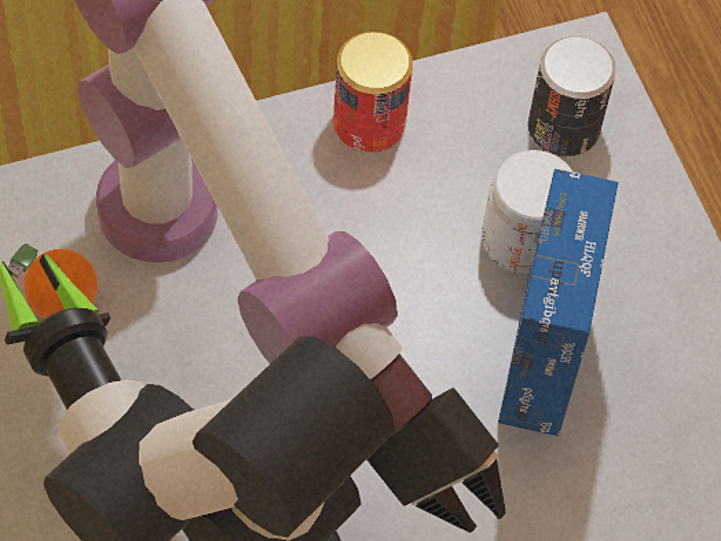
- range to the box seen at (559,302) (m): 1.79
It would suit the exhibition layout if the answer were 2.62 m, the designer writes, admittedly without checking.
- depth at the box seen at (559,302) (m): 1.79
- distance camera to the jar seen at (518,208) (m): 1.95
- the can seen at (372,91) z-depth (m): 2.01
